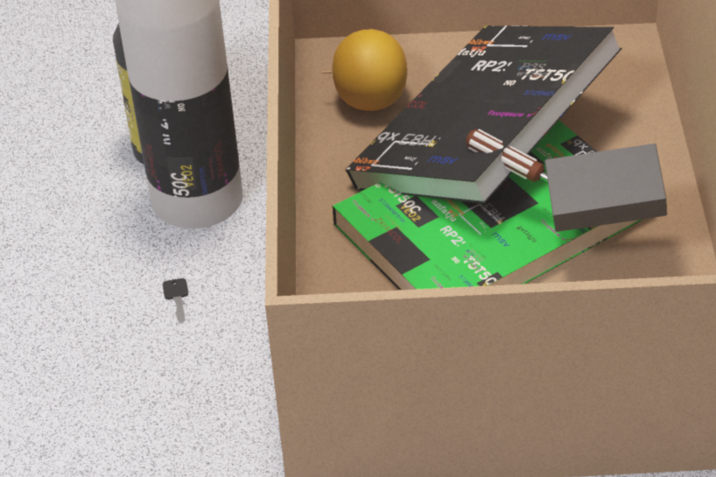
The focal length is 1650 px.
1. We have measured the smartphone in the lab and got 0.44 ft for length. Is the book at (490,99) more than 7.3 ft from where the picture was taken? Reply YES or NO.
NO
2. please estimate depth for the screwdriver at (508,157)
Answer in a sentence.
The camera is separated from the screwdriver at (508,157) by 4.9 ft.
